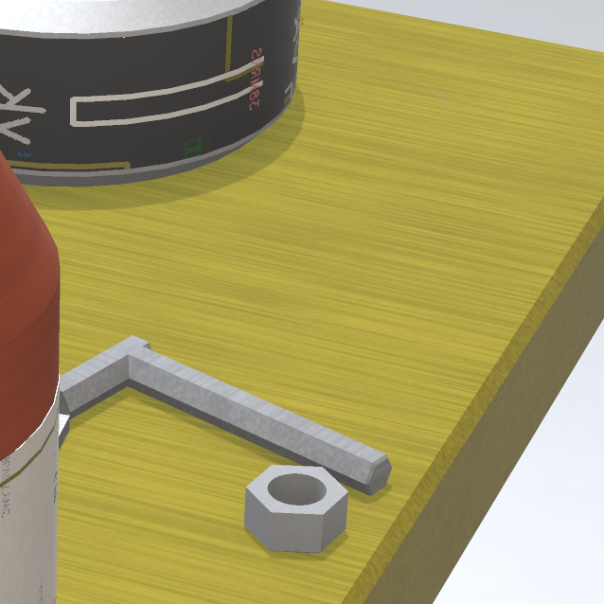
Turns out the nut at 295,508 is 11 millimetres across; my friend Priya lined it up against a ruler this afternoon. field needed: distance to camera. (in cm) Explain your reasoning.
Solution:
Physical size = 1.1 cm (as stated)
Endpoints: (245, 506), (346, 511)
Size in pixels = sqrt((346 - 245)^2 + (511 - 506)^2) = 101 px
Focal length ≈ 3130 px
Distance from the camera = focal length * physical size / size in pixels = 3130 * 1.1 / 101 = 34.1 cm
